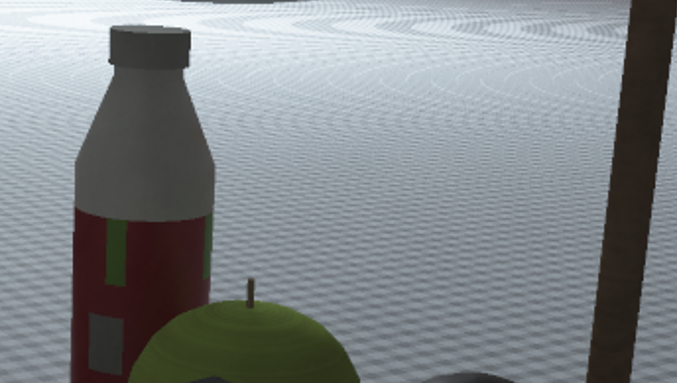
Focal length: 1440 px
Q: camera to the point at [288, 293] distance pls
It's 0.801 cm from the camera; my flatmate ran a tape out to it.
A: 0.801 cm can't be right. It looks like about 0.801 m.
